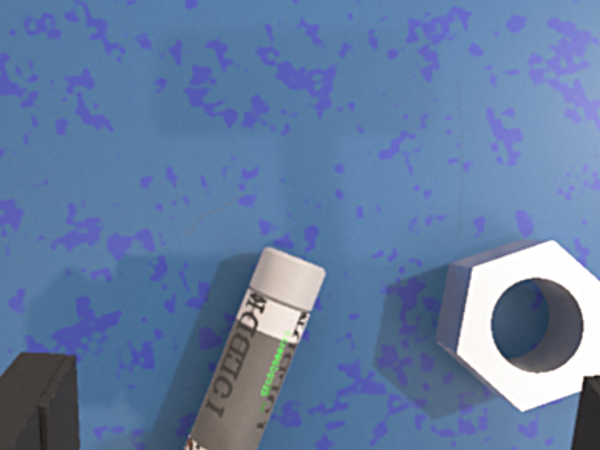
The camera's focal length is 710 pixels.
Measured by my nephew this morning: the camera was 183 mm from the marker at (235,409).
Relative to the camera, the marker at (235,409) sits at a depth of 183 mm.
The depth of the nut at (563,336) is 199 mm.
